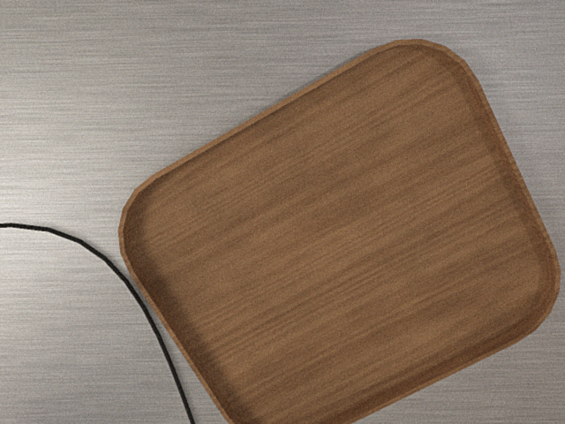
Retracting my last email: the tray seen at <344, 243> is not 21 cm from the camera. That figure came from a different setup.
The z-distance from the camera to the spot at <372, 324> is 37.8 cm.
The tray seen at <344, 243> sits 36.4 cm from the camera.
